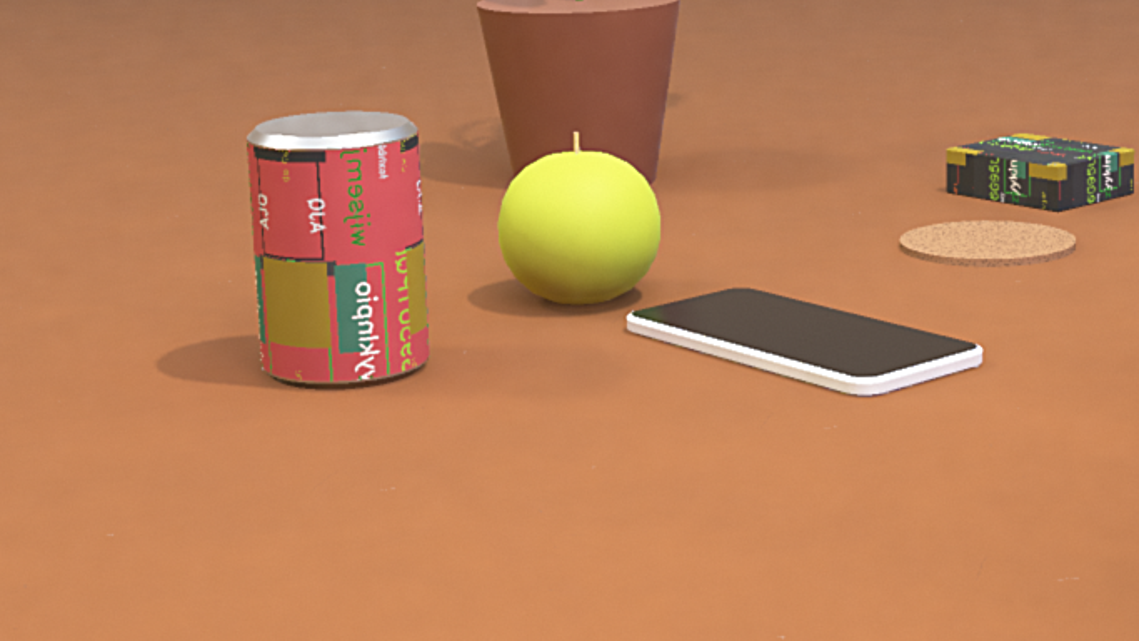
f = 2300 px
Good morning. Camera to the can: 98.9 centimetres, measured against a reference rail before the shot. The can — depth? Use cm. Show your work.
Depth = 98.9 cm (given)
There's nothing to calculate: the depth is 98.9 cm.
